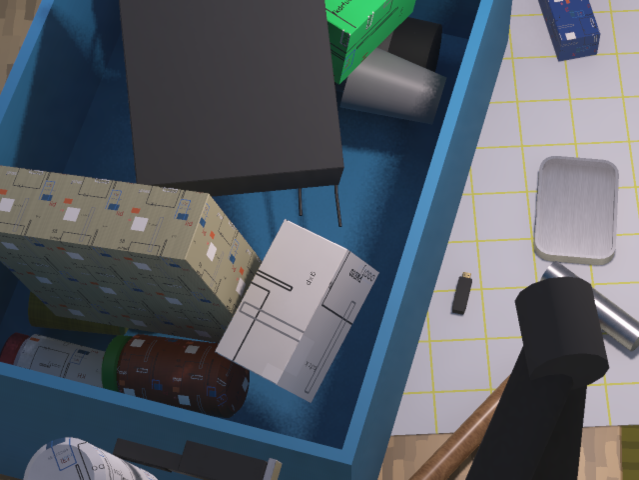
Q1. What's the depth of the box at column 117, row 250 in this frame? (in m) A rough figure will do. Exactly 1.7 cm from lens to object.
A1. I think there's been a mix-up: it looks like 1.7 metres, not 1.7 cm.

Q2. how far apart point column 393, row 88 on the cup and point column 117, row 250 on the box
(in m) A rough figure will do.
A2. Close to 0.4 metres.

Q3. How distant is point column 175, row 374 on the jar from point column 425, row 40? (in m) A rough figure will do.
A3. They're about 0.5 metres apart.

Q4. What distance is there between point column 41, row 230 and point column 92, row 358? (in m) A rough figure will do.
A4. My estimate is 0.2 metres.

